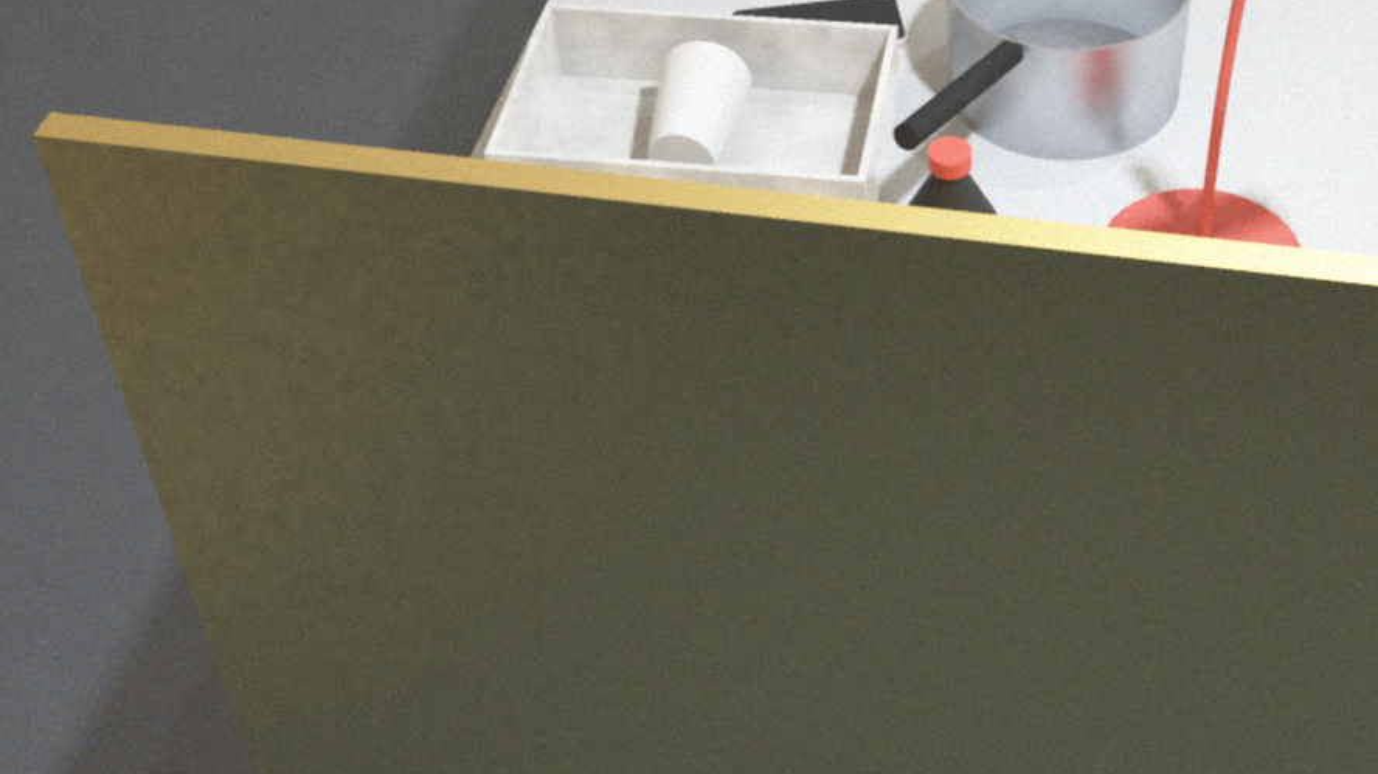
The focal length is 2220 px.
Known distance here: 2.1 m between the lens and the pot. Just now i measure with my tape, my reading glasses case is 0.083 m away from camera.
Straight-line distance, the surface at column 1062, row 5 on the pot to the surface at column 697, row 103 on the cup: 0.4 m.
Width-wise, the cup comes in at 0.07 m.
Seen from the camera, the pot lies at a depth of 2.1 m.
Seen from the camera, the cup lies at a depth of 1.92 m.
